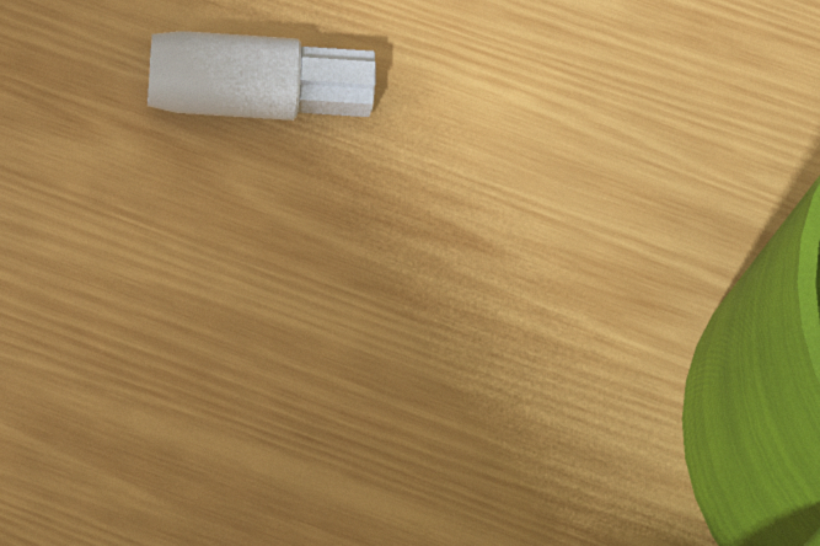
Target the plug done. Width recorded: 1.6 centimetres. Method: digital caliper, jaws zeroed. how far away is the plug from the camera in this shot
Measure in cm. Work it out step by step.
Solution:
Physical size = 1.6 cm, as given
Edges: (259, 116), (264, 37)
Apparent size = √((264 − 259)² + (116 − 37)²) = 79 px
Focal length ≈ 2450 px
Depth = focal length × physical size / apparent size = 2450 × 1.6 / 79 = 49.6 cm
